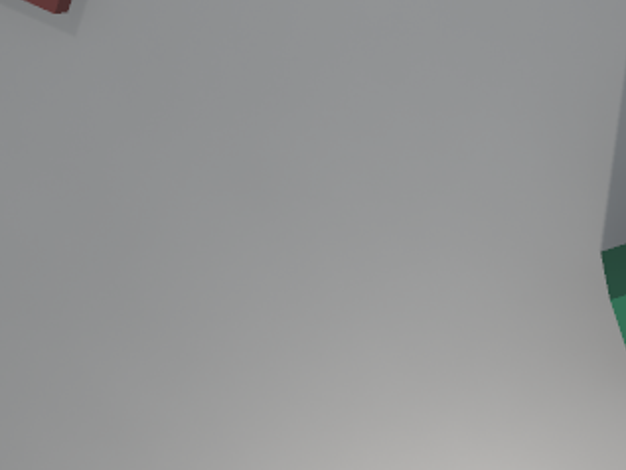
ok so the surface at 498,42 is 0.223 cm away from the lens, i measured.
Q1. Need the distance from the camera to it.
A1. About 0.223 m, going by the photo. Is 0.223 cm a typo?

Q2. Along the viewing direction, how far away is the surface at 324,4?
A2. 0.229 m

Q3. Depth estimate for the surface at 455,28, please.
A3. 0.224 m

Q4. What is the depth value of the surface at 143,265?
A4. 0.254 m

